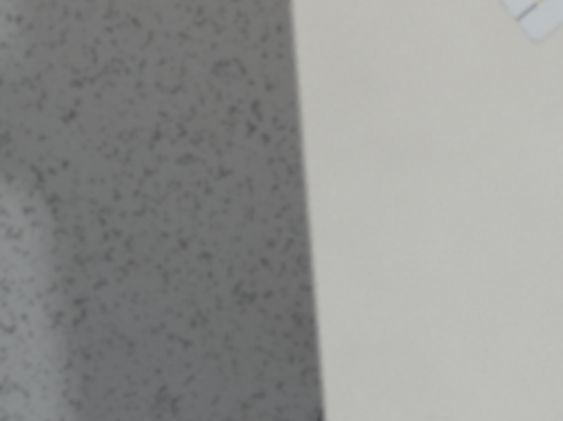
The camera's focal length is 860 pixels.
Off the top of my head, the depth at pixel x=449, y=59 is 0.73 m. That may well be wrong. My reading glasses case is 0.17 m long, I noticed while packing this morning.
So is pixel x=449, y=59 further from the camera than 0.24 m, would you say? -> Yes.
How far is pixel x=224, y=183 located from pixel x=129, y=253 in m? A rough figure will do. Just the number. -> 0.17
